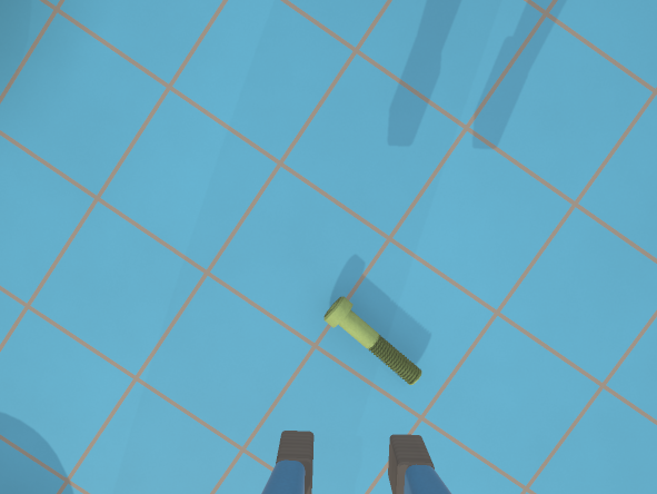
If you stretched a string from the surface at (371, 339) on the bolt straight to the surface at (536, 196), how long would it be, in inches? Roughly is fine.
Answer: Approx. 3 in
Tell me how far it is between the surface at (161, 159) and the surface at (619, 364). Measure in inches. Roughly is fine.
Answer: Approx. 8 in
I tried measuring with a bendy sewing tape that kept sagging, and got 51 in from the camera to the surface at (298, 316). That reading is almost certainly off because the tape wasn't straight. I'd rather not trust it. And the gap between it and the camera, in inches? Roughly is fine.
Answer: Approx. 8 in
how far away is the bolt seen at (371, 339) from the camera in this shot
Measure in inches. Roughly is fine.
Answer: Approx. 7 in
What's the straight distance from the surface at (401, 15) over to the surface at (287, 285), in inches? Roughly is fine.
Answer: Approx. 5 in
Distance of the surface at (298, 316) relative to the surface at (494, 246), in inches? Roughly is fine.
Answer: Approx. 3 in
